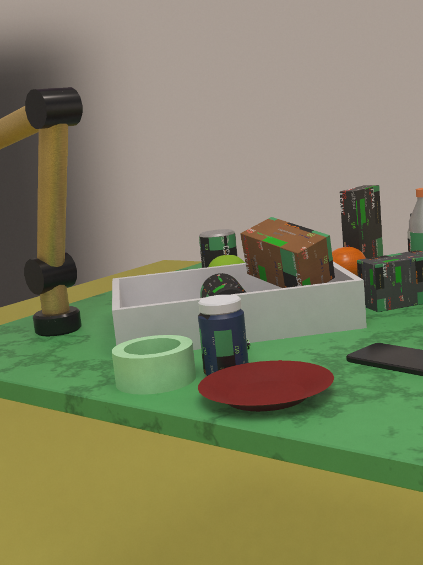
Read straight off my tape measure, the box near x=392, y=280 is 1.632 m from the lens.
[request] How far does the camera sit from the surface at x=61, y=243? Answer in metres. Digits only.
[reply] 1.679
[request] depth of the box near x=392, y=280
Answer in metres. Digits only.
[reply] 1.632
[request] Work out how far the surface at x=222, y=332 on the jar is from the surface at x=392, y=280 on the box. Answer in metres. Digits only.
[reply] 0.496
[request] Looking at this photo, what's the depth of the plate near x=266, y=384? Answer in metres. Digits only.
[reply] 1.25
